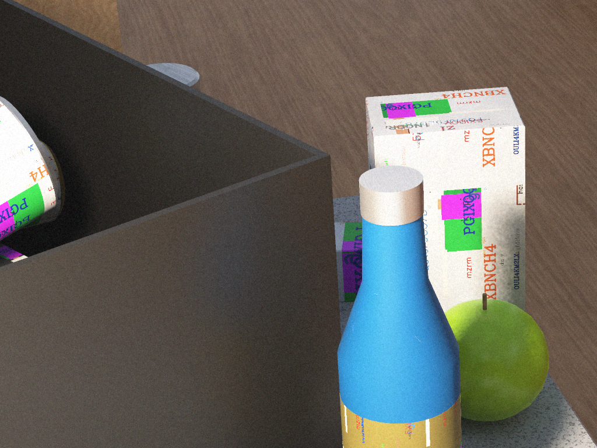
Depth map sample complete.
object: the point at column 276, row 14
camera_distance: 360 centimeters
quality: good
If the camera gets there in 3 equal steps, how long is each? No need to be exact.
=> 120 centimeters
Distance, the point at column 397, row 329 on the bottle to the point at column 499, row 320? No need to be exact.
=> Roughly 20 centimeters
